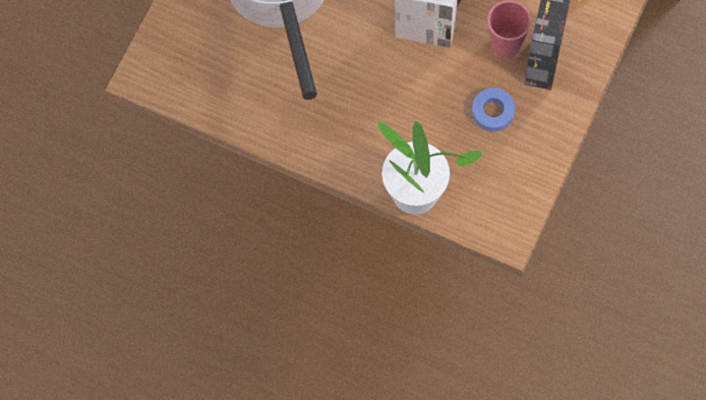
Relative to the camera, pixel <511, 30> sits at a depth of 2.92 m.
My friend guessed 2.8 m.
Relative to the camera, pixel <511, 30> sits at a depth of 2.92 m.
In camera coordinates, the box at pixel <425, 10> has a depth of 2.81 m.
